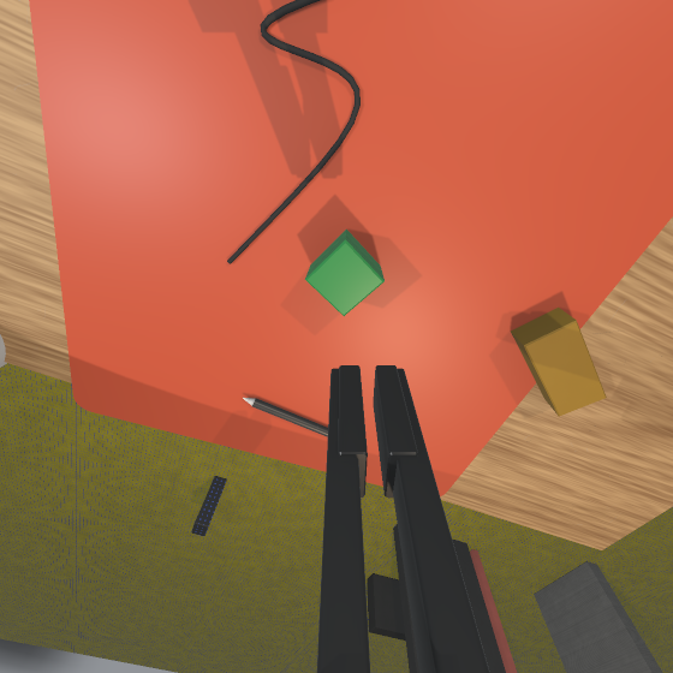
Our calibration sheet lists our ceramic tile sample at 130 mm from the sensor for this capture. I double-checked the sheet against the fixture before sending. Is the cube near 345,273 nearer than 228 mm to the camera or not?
Yes.
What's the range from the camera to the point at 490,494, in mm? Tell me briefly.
Relative to the camera, the point at 490,494 sits at a depth of 343 mm.
